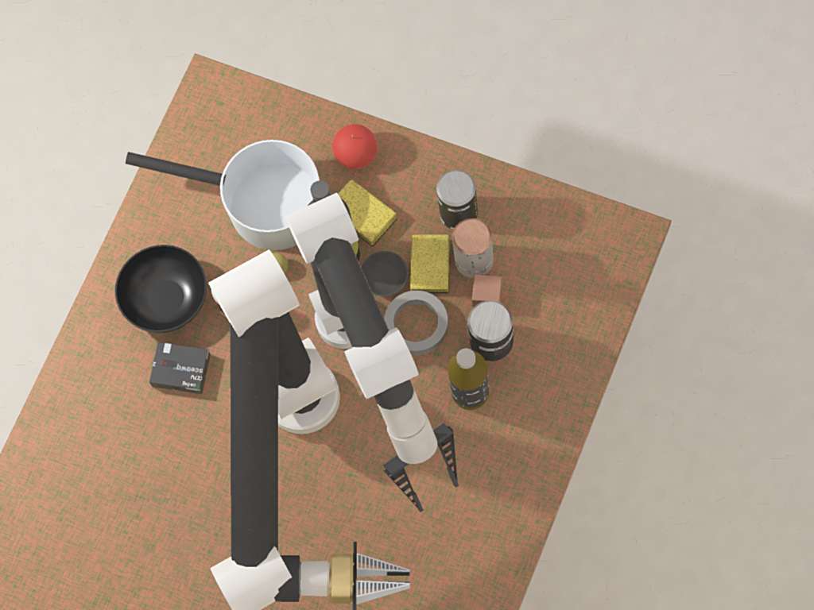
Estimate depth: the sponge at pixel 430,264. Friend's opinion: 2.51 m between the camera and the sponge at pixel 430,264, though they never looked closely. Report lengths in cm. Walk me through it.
True span ~ 6.4 cm
Edges: (411, 263), (448, 264)
Span in the image = sqrt((448 - 411)**2 + (264 - 263)**2) = 37 px
Focal length ~ 1940 px
Depth = focal length * true span / span in the image = 1940 * 6.4 / 37 = 335.6 cm
